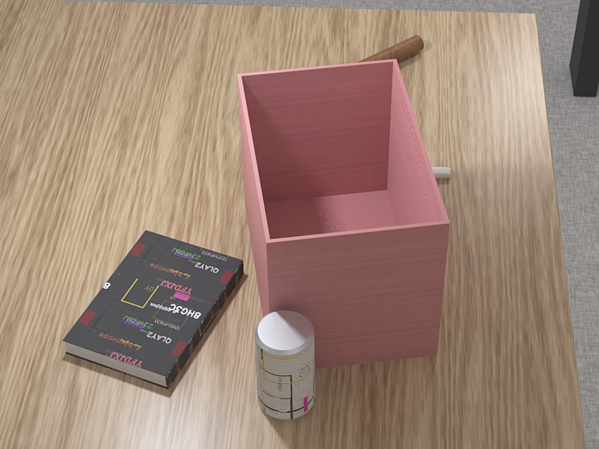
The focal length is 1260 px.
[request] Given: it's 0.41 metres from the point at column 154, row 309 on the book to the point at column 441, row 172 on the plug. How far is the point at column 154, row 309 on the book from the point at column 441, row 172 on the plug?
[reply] 0.41 metres.
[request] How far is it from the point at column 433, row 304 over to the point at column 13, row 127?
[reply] 0.65 metres.
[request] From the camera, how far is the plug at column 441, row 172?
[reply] 1.56 metres.
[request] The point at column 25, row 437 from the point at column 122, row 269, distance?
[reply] 0.23 metres.
